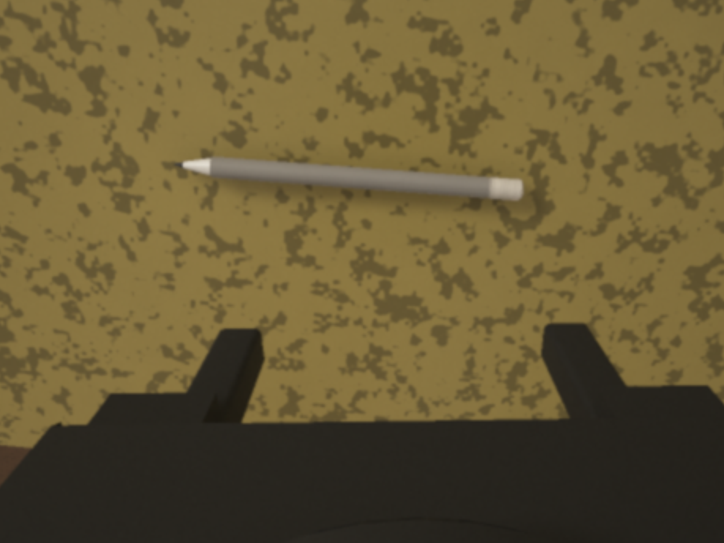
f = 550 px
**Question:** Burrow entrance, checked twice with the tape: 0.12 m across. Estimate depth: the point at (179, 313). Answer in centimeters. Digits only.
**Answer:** 23.5

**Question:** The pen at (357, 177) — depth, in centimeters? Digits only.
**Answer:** 19.6

